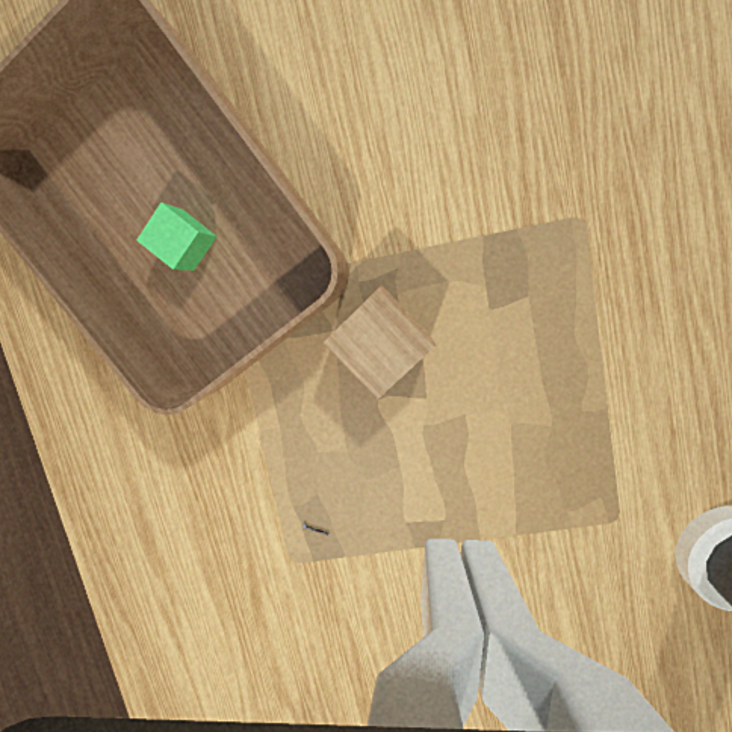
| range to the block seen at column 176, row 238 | 355 mm |
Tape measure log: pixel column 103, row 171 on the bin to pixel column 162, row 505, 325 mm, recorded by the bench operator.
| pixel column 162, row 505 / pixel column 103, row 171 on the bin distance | 325 mm |
